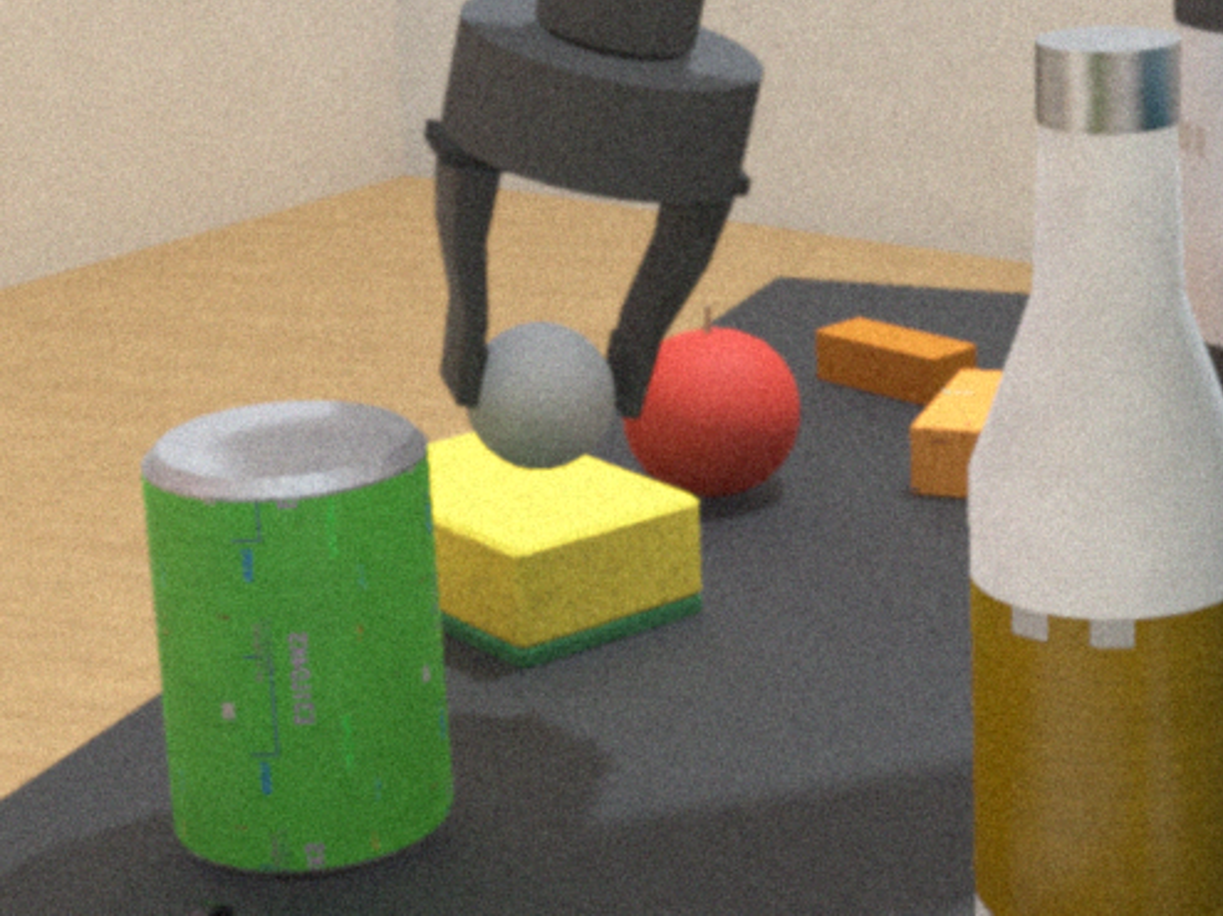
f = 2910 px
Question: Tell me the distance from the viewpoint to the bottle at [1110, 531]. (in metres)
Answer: 0.597 meters

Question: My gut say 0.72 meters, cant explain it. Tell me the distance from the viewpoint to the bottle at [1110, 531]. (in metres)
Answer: 0.597 meters

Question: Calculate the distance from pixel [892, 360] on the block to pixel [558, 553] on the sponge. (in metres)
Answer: 0.287 meters

